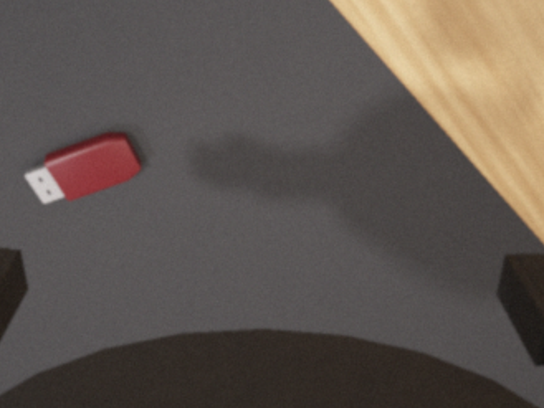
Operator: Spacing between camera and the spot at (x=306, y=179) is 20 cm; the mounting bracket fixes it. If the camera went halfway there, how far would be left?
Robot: That would be 10 cm.
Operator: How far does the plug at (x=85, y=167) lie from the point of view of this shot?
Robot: Depth: 17.6 cm.
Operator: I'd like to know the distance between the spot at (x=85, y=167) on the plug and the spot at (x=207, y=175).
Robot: 3.7 cm
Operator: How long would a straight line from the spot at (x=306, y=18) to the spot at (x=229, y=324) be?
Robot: I get 12 cm.
